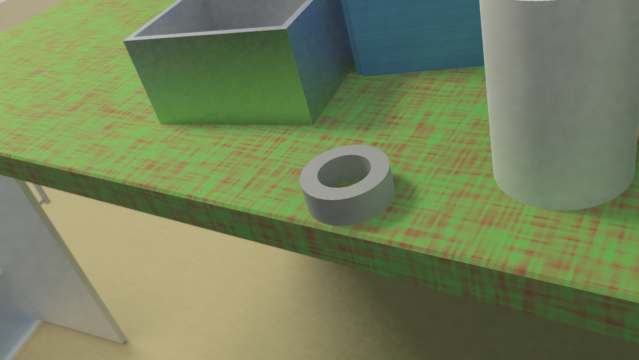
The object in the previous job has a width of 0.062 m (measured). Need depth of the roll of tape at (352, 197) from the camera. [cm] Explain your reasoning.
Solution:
True size ≈ 5.1 cm
Opposite edges: (305, 198), (390, 171)
Size in the image = √((390 - 305)² + (198 - 171)²) = 89 px
Focal length ≈ 590 px
Depth = focal length × true size / size in the image = 590 × 5.1 / 89 = 33.8 cm
